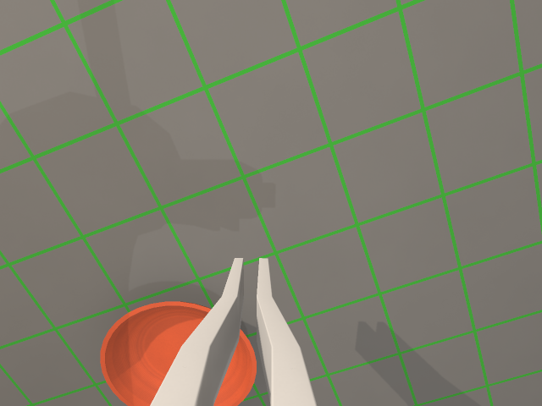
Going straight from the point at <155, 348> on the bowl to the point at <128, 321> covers 3 cm.
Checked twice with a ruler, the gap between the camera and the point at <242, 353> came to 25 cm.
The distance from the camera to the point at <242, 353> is 25 cm.
